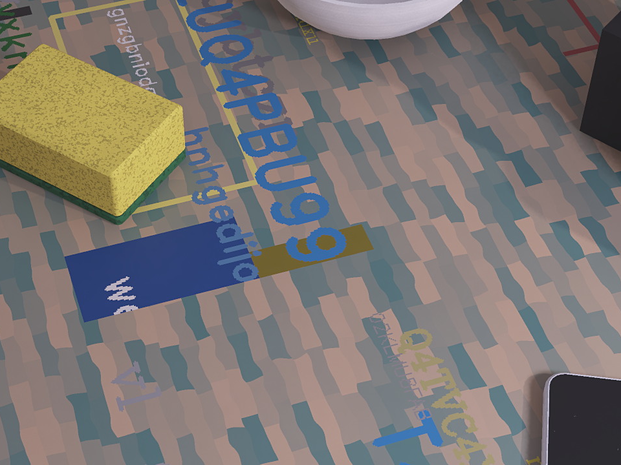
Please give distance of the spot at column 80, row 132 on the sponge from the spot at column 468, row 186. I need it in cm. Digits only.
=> 20.7
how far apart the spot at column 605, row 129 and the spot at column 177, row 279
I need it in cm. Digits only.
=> 24.9
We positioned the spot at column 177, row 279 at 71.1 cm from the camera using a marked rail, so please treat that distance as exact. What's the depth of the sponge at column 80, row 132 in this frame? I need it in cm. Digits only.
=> 72.5
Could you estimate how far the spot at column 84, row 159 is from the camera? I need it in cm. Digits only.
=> 71.2
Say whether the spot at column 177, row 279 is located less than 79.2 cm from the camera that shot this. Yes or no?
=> yes
